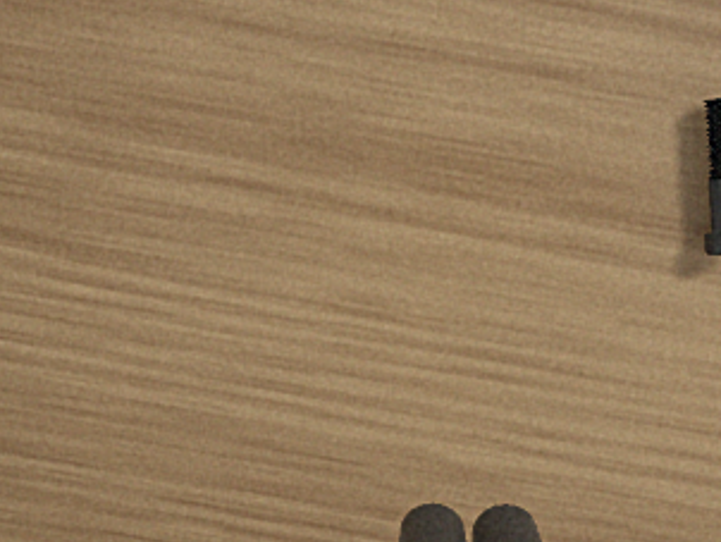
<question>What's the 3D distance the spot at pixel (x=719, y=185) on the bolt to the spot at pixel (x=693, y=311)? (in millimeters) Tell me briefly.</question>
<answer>34 mm</answer>
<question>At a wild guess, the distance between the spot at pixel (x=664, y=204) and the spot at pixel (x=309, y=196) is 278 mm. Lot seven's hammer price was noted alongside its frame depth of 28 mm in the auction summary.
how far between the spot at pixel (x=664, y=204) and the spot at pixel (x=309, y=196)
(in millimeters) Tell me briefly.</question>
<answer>Roughly 92 mm in a straight line.</answer>
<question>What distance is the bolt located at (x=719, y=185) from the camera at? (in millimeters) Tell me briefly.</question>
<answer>Roughly 190 mm.</answer>
